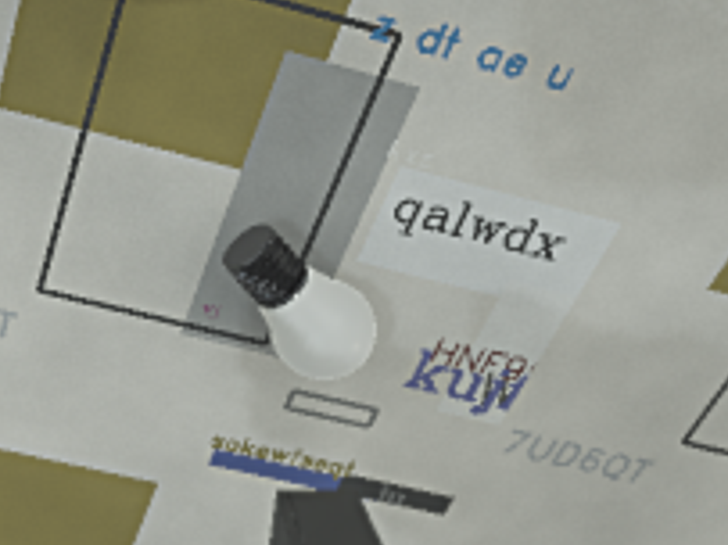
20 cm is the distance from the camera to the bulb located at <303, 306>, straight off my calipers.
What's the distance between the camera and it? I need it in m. It's 0.2 m away.
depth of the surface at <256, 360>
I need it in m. The depth is 0.227 m.
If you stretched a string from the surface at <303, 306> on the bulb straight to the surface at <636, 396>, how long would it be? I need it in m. I get 0.102 m.
